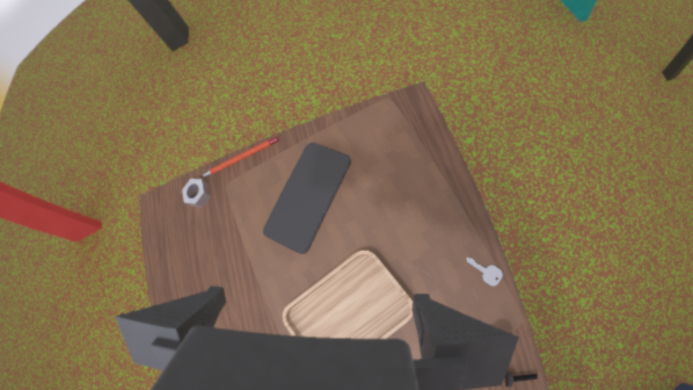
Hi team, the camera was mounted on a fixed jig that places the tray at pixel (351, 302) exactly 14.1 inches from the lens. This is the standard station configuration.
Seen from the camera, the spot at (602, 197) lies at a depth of 40.6 inches.
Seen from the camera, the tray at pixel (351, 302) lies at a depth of 14.1 inches.
